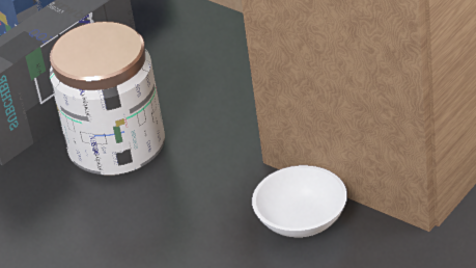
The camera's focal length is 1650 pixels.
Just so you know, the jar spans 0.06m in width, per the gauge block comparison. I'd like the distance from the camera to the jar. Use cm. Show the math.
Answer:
Real size = 6.0 cm (your figure)
Edge pixels: (58, 108), (156, 88)
Apparent size = √((156 - 58)² + (108 - 88)²) = 100 px
Depth = focal length × real size / apparent size = 1650 × 6.0 / 100 = 99.0 cm
